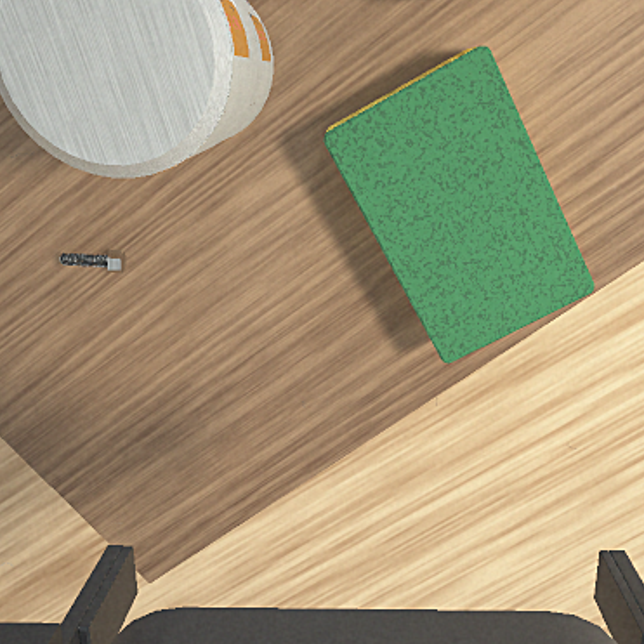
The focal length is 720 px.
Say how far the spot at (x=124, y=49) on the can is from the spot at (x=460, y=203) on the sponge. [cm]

14.7 centimetres

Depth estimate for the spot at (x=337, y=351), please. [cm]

35.2 centimetres

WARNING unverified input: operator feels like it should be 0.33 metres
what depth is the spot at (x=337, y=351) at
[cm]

35.2 centimetres

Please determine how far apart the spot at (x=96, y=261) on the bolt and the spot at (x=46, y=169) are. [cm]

4.5 centimetres

